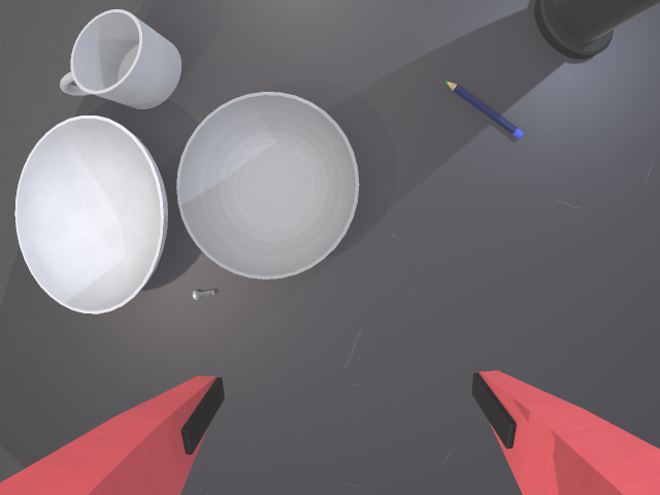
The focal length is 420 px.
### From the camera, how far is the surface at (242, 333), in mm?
About 420 mm.

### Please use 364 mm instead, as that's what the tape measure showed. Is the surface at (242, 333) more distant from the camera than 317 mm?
Yep.

